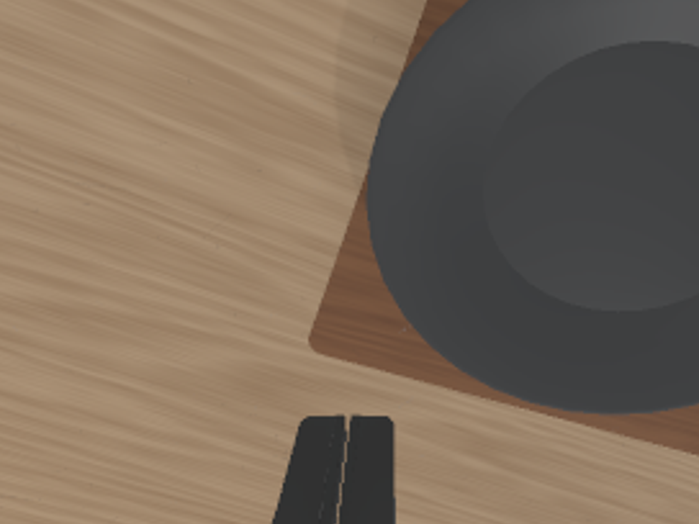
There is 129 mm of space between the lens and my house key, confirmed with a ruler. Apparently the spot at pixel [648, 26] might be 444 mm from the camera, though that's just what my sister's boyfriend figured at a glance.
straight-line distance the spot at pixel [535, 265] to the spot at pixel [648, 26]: 122 mm
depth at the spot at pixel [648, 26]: 367 mm
